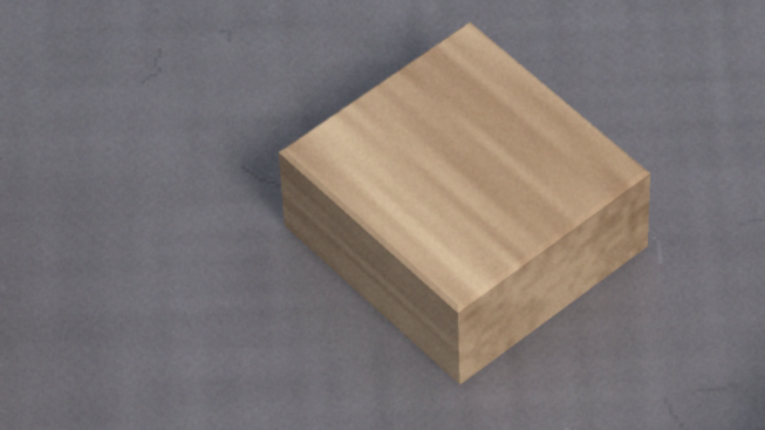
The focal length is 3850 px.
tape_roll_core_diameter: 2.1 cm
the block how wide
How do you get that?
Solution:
Depth ~ 60.4 cm
Endpoints: (356, 98), (576, 298)
Size in pixels = sqrt((576 - 356)**2 + (298 - 98)**2) = 297 px
Actual size = depth * size in pixels / focal length = 60.4 * 297 / 3850 = 4.7 cm
